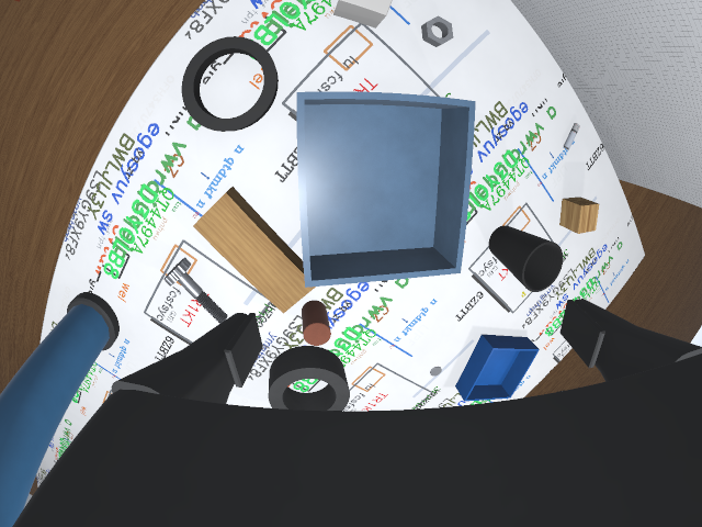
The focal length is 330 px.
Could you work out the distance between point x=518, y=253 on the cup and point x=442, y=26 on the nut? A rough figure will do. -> 29 centimeters
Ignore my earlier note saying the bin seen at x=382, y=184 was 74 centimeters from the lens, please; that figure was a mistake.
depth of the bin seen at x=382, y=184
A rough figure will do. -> 38 centimeters
